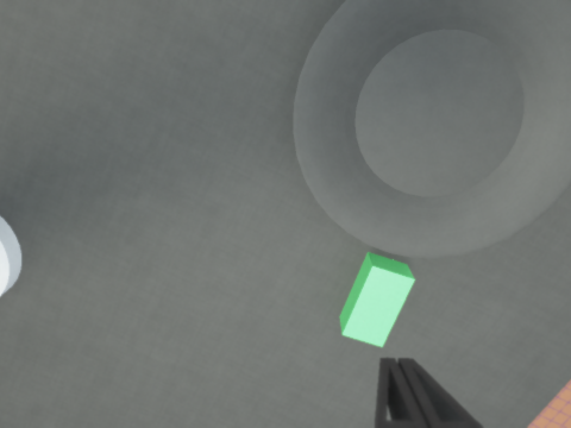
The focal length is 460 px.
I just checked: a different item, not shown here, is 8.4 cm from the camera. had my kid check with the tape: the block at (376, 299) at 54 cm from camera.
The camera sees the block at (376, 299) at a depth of 54 cm.
